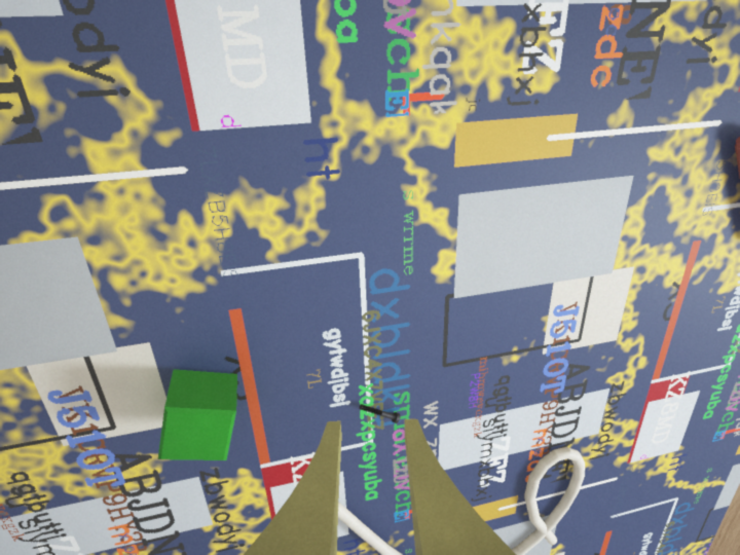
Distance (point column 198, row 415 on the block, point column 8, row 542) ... 137 millimeters
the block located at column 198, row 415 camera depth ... 186 millimeters
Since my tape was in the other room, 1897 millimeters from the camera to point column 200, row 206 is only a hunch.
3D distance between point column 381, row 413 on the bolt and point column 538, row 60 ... 182 millimeters
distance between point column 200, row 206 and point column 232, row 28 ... 64 millimeters
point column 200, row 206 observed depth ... 178 millimeters
